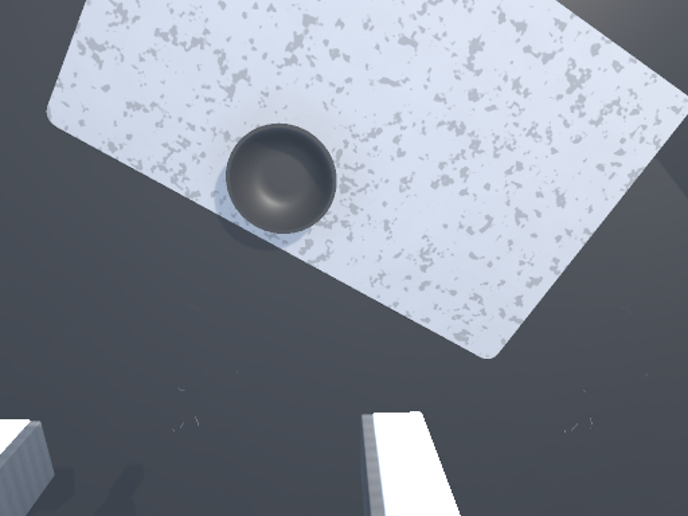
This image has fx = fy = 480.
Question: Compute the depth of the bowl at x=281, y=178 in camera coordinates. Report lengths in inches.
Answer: 15.5 in

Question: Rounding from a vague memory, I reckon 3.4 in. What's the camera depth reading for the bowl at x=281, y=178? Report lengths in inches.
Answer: 15.5 in

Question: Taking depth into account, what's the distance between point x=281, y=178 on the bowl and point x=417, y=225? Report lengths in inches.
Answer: 4.8 in

